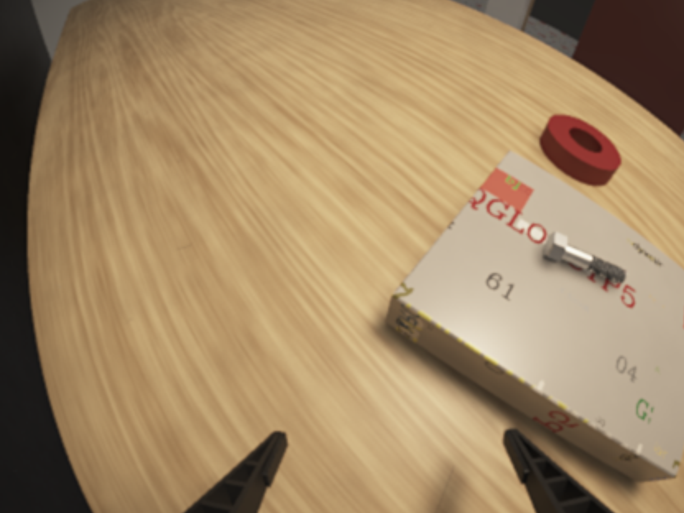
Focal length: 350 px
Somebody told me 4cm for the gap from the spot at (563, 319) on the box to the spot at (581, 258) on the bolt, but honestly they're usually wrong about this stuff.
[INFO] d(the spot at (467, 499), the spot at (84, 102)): 47cm.
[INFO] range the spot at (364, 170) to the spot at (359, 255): 6cm.
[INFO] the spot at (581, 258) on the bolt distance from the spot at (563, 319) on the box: 3cm.
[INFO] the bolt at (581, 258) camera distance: 13cm.
